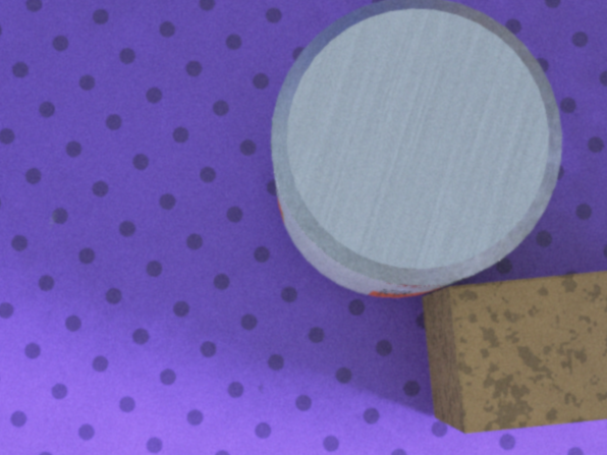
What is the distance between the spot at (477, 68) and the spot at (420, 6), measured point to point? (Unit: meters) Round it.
0.02
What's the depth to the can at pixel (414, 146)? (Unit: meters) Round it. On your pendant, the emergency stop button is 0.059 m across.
0.4
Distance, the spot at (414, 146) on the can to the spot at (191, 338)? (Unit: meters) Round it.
0.14
